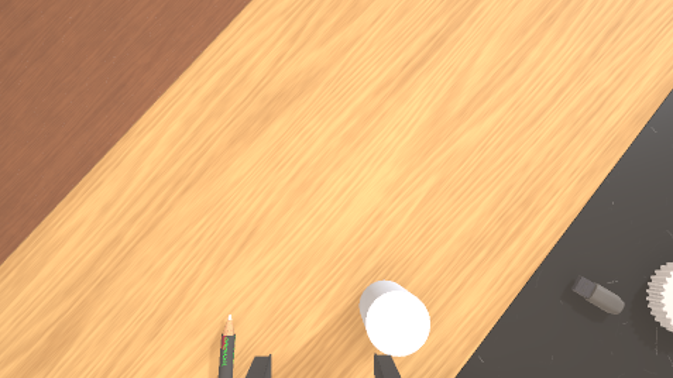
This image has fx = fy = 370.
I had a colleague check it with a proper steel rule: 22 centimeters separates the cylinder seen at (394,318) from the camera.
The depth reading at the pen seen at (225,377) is 25.9 centimeters.
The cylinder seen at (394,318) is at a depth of 22 centimeters.
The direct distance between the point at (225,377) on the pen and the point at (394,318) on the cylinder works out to 13.7 centimeters.
